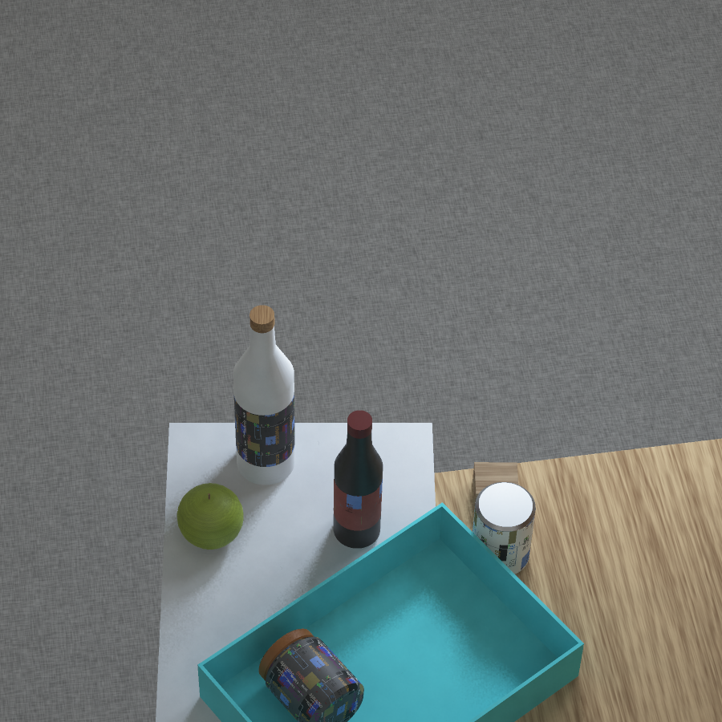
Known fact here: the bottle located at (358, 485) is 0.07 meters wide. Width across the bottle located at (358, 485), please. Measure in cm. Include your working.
True span = 7.0 cm (from the question)
No estimate is needed, so the answer is 7.0 cm.
